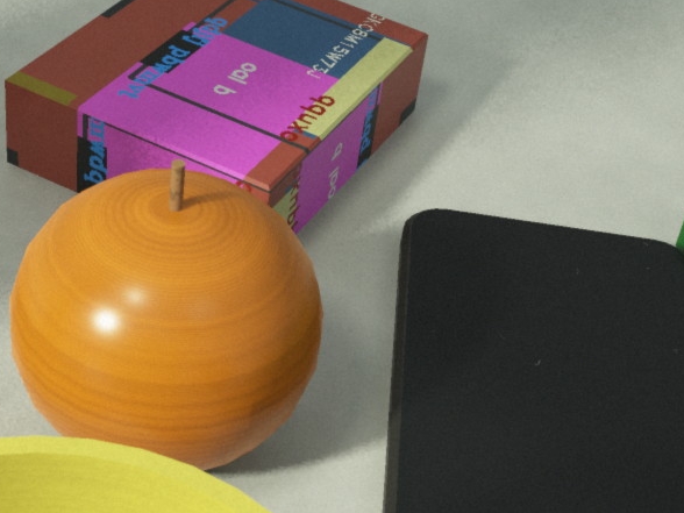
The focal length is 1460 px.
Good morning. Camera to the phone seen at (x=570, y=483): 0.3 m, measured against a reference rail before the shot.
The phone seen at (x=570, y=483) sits 0.3 m from the camera.
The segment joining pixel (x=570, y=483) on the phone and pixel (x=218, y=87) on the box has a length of 0.136 m.
